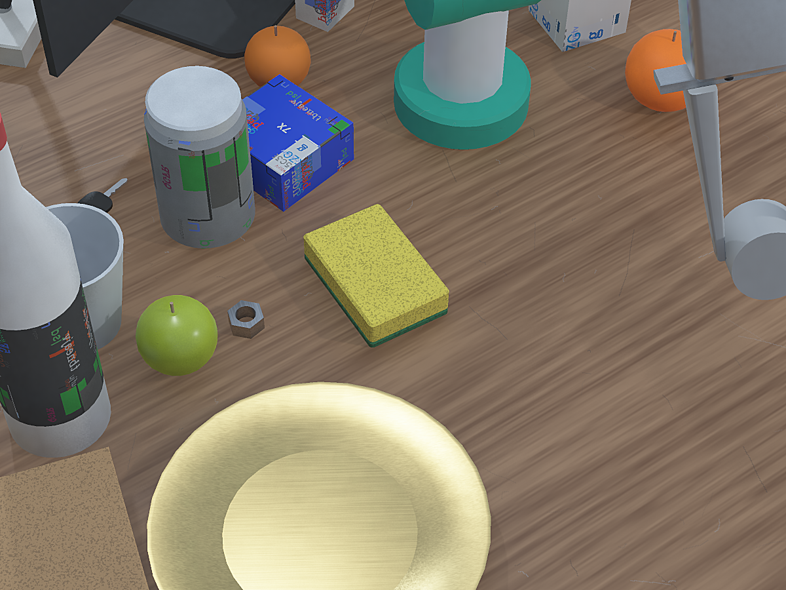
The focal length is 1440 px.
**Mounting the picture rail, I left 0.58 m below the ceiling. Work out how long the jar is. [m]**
0.15

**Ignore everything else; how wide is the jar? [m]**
0.077

